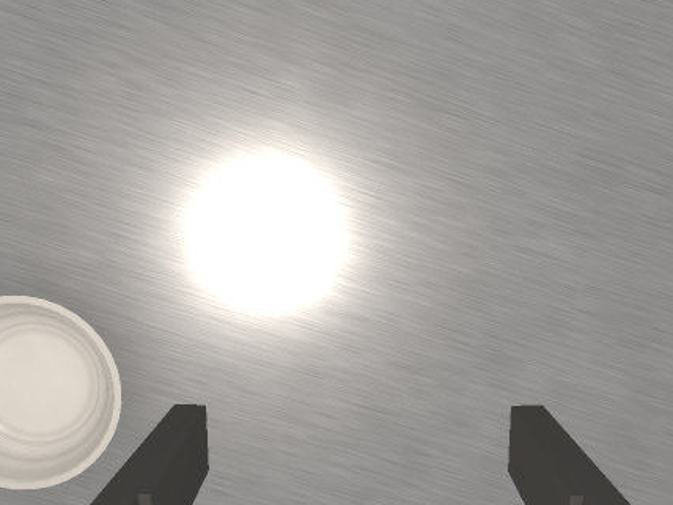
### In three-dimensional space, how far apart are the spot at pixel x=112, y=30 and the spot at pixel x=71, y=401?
That's roughly 169 mm.

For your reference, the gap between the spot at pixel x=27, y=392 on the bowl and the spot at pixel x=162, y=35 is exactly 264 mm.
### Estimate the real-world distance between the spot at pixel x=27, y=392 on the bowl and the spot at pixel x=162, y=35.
Straight line: 264 mm.

